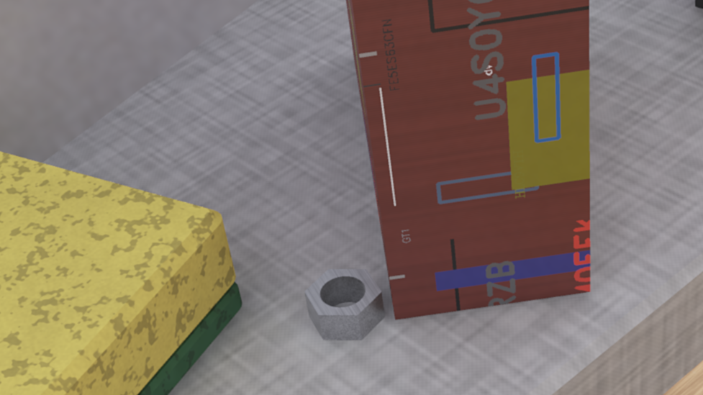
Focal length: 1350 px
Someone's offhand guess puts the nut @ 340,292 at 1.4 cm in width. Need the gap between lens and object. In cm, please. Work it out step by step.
True span ~ 1.4 cm
Endpoints: (306, 304), (383, 304)
Span in pixels = 383 - 306 = 77 px
Distance = focal length * true span / span in pixels = 1350 * 1.4 / 77 = 24.5 cm
